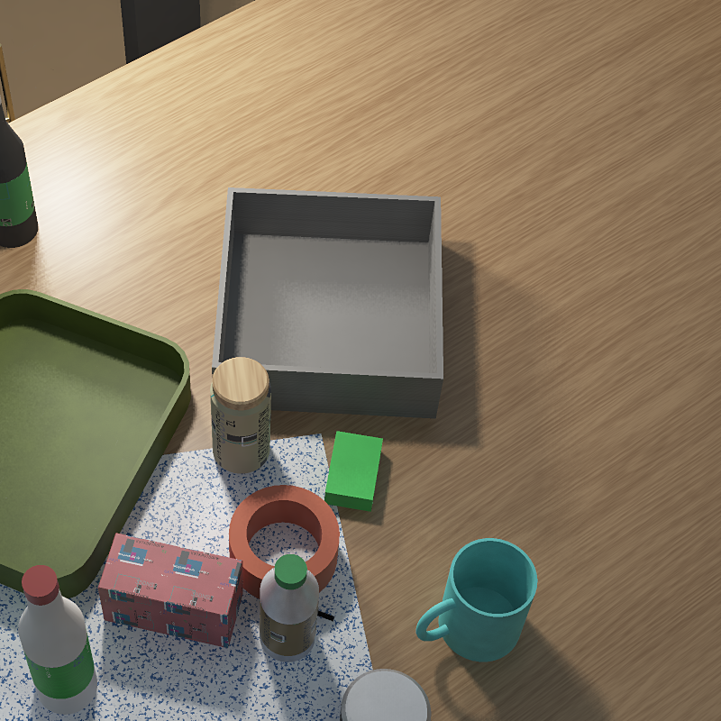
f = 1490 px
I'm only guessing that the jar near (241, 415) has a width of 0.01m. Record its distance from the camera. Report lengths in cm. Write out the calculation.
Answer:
Actual size ≈ 5.9 cm
Edge pixels: (211, 415), (269, 415)
Size in the image = 269 − 211 = 58 px
Distance from the camera = focal length × actual size ÷ size in the image = 1490 × 5.9 ÷ 58 = 151.6 cm
